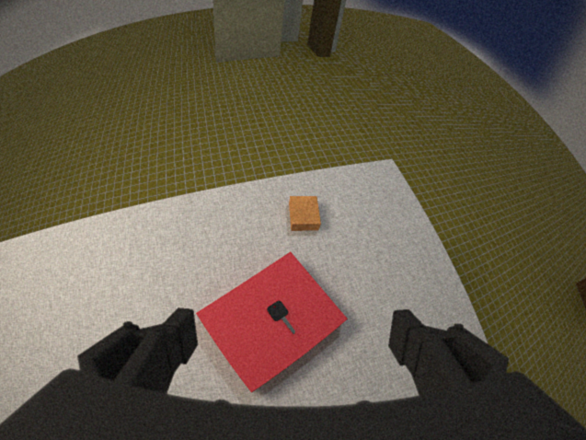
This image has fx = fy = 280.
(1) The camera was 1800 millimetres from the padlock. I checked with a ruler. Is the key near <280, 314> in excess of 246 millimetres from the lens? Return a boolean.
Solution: True
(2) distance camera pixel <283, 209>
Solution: 536 millimetres
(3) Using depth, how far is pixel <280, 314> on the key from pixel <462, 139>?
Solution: 2309 millimetres
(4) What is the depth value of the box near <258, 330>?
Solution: 375 millimetres
